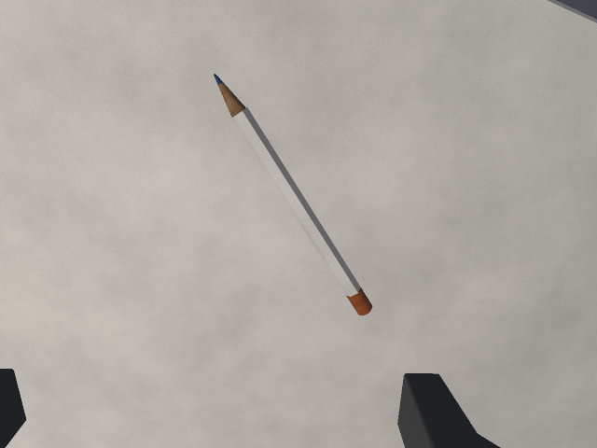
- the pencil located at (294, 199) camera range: 21 centimetres
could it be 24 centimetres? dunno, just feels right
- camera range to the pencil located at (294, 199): 21 centimetres
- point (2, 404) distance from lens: 9.9 centimetres
